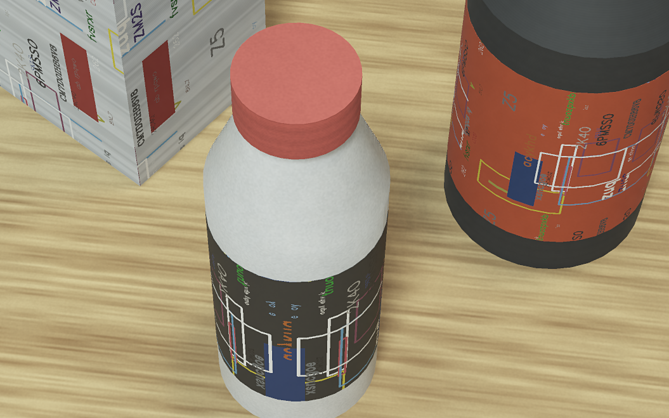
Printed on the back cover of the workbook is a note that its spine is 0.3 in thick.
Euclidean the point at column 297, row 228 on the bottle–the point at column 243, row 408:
3.8 in
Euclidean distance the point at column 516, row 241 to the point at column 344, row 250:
4.2 in
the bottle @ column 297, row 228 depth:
14.5 in
